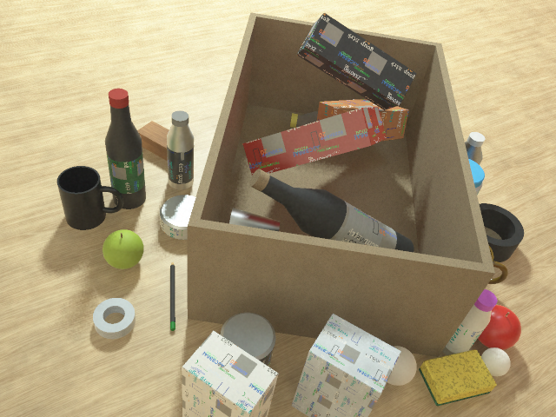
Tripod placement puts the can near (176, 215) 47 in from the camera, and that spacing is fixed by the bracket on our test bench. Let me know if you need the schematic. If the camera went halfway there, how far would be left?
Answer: 23.5 in
